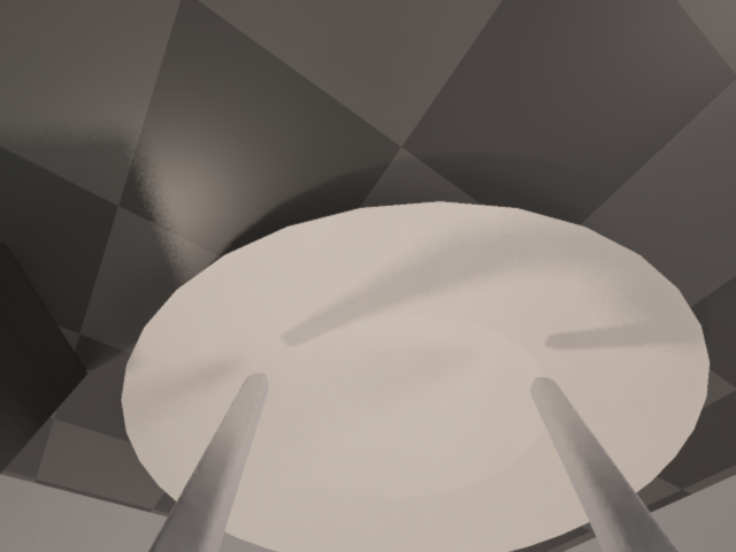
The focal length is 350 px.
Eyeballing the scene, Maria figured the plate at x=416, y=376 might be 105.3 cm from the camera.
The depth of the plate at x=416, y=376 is 13.4 cm.
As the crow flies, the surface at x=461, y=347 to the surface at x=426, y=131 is 7.5 cm.
